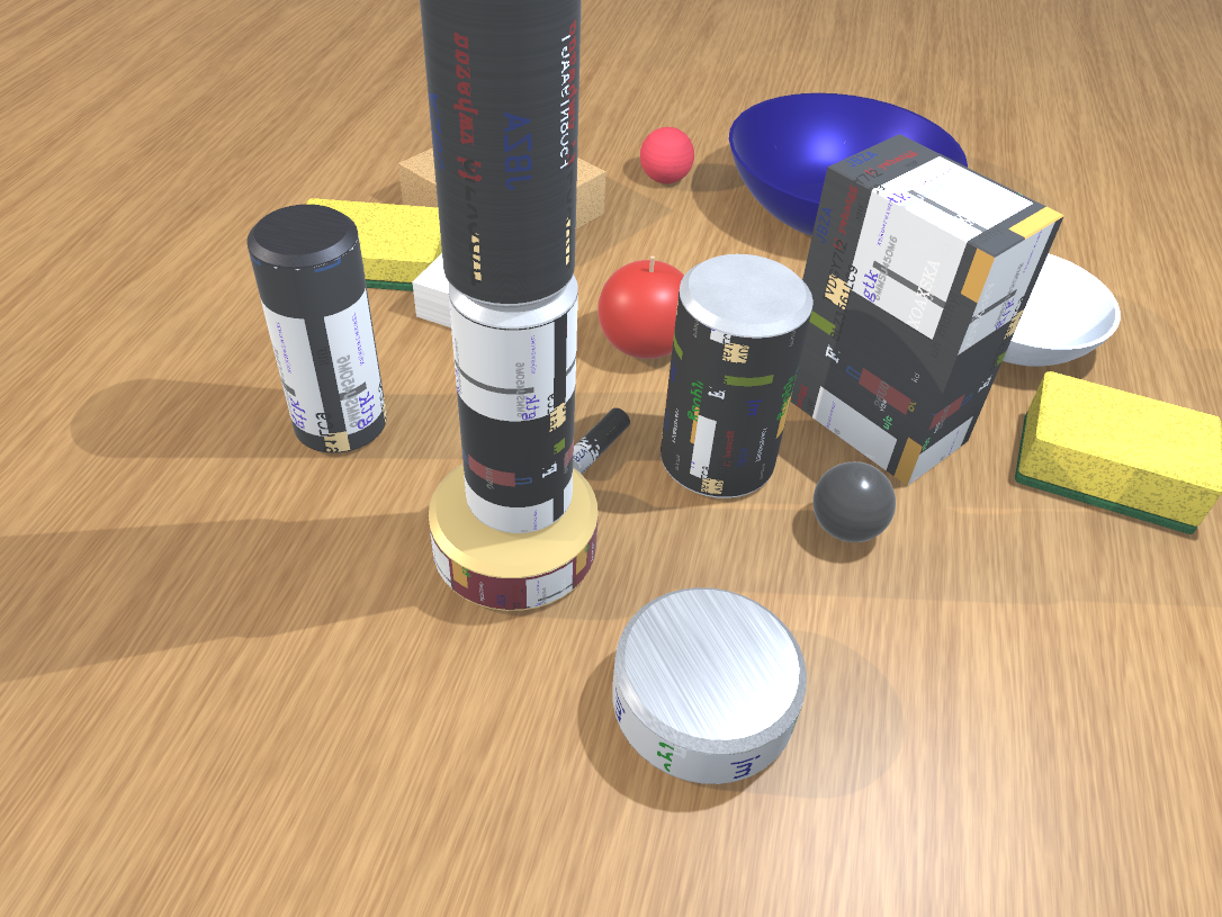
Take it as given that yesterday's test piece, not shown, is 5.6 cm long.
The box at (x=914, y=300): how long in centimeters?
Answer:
My estimate is 16.5 cm.
